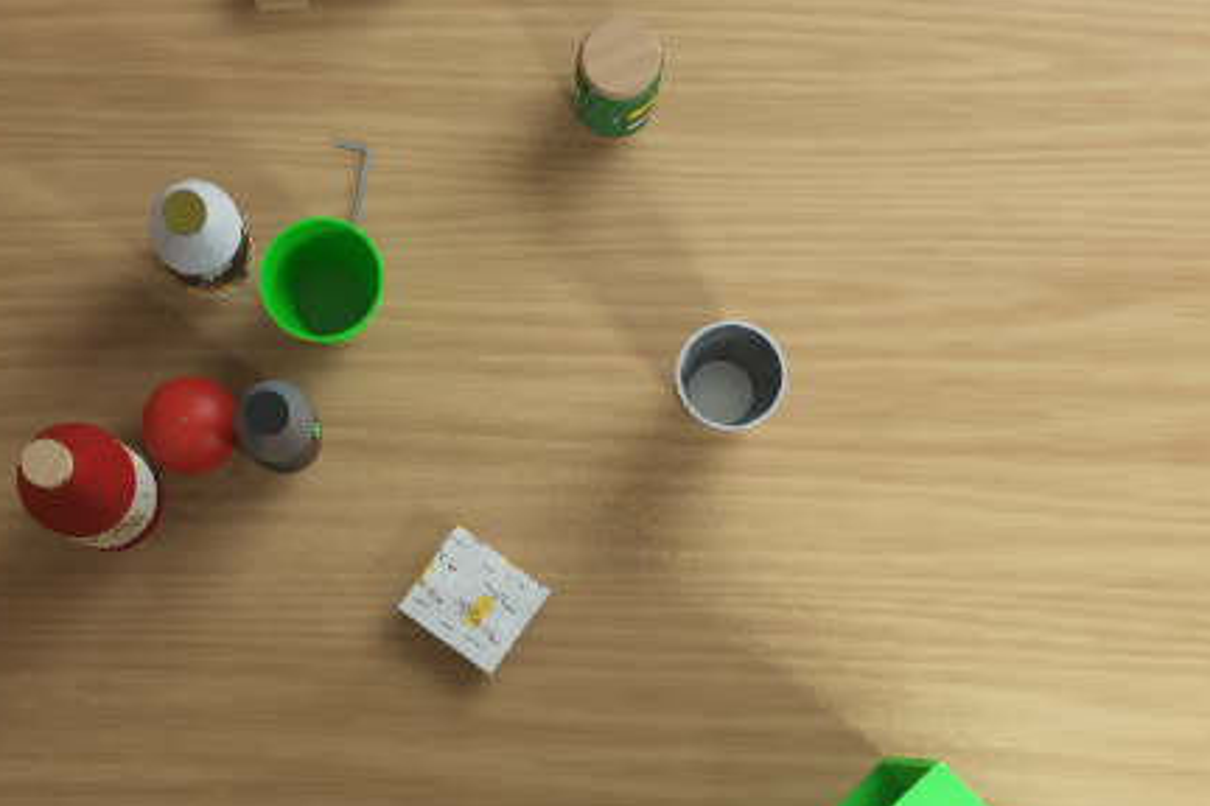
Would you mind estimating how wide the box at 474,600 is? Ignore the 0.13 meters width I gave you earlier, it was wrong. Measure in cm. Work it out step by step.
Depth ≈ 204.5 cm
Edge pixels: (427, 566), (520, 633)
Span in pixels = √((520 - 427)² + (633 - 566)²) = 115 px
Focal length ≈ 2820 px
Physical span = depth × span in pixels / focal length = 204.5 × 115 / 2820 = 8.3 cm
